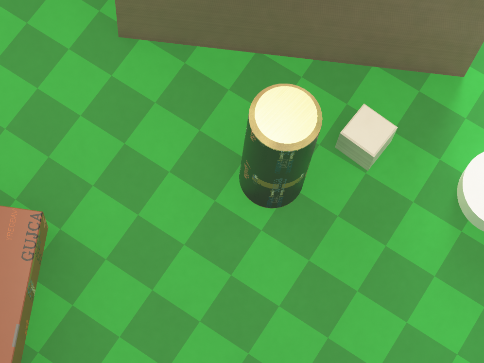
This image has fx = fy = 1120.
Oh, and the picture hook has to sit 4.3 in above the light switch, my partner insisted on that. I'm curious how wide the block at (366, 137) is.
About 1.4 in
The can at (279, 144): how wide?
About 2 in
